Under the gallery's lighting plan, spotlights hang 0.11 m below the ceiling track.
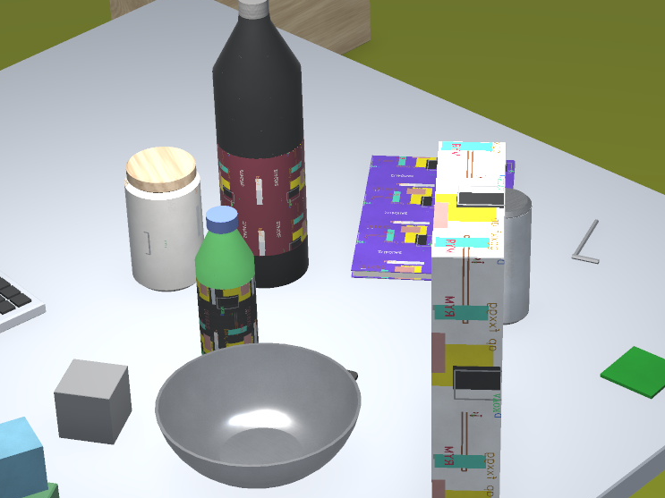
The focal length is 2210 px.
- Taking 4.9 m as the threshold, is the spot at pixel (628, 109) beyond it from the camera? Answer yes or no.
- No
